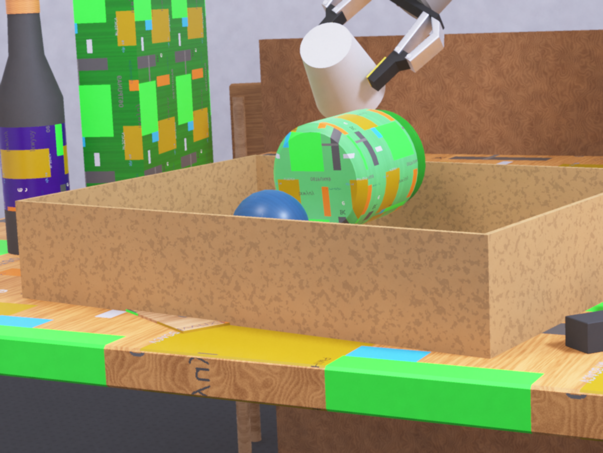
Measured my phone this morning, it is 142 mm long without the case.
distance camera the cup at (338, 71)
The depth is 1267 mm.
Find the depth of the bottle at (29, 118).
I'd say 1204 mm.
